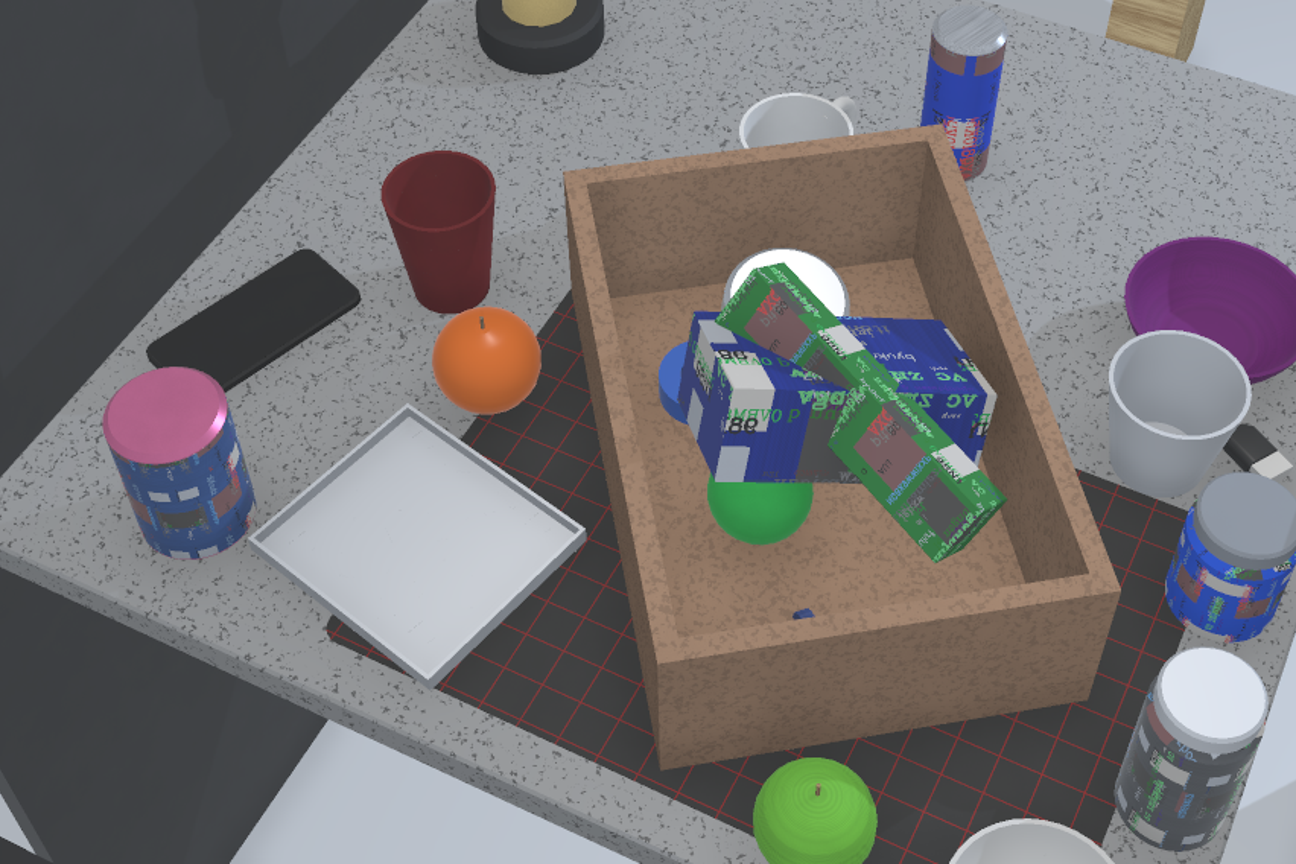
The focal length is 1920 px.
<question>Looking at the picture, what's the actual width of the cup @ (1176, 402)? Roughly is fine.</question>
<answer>roughly 9 cm</answer>
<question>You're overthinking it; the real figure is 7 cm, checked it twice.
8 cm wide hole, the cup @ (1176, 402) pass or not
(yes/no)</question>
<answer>yes</answer>
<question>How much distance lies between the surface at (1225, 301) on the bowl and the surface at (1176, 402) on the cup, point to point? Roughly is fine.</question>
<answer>roughly 9 cm</answer>
